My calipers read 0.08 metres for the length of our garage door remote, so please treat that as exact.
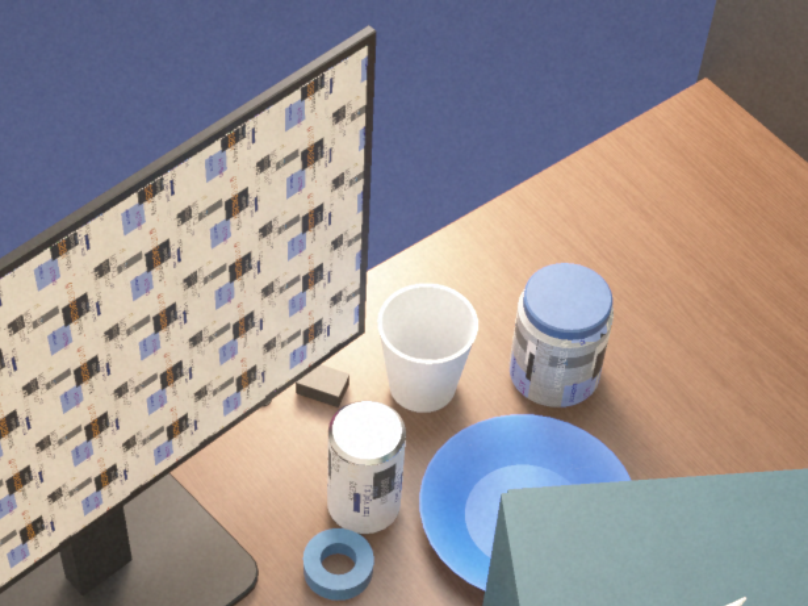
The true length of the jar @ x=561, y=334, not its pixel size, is 0.13 metres.
